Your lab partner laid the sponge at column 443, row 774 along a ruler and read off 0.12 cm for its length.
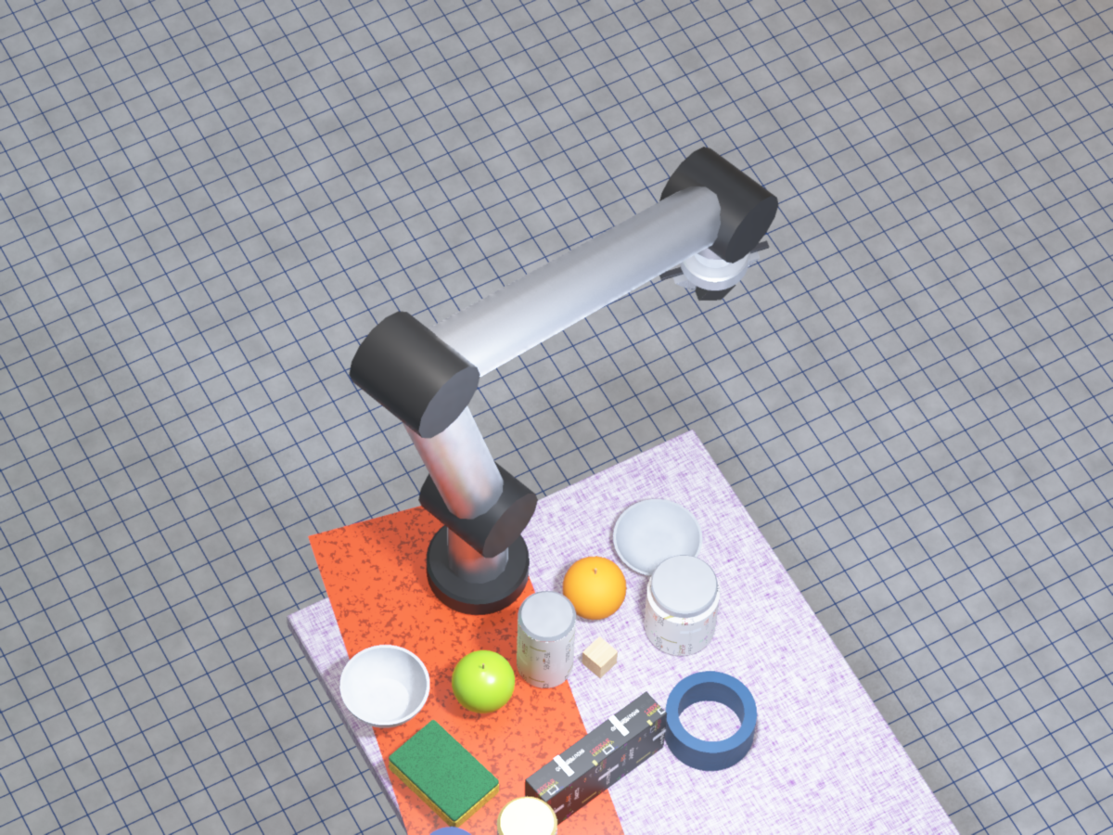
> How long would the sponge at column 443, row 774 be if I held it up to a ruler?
That 0.12 cm doesn't fit this picture. I'd estimate 0.12 m.
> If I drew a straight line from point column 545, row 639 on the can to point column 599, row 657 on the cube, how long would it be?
approx 0.11 m
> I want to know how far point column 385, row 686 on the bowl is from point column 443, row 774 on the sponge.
roughly 0.14 m
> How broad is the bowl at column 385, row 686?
I'd estimate 0.1 m.
